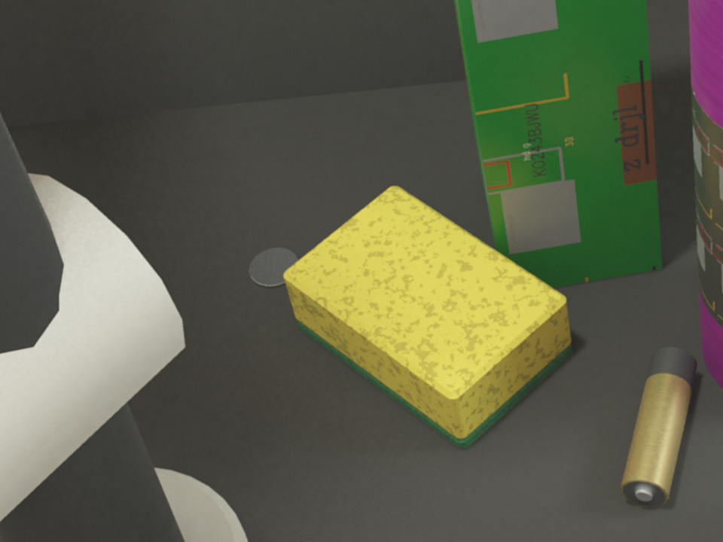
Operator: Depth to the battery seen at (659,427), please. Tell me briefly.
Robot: About 72.9 centimeters from the camera.
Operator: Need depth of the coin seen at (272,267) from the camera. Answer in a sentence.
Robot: Its depth is about 83.7 centimeters.
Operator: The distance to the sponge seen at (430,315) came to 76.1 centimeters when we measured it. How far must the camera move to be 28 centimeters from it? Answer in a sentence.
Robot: Going by the figure you gave, it's 48.1 centimeters.
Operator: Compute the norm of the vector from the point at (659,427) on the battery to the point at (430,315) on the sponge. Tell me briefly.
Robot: 10.2 centimeters
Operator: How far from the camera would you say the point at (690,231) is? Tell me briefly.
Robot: Depth: 81.6 centimeters.
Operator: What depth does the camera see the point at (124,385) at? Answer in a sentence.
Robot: It's 59.8 centimeters away.
